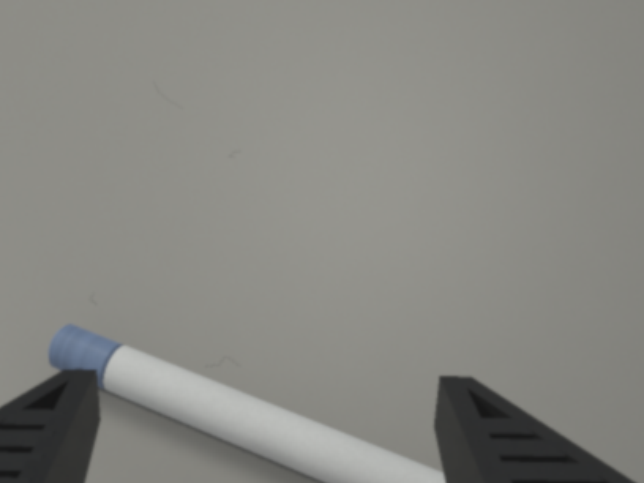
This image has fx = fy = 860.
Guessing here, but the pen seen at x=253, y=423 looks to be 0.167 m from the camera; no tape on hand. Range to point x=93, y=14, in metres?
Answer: 0.231 m
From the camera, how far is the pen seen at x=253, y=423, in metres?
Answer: 0.166 m
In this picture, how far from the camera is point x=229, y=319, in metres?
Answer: 0.187 m
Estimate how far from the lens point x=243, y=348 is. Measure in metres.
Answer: 0.183 m
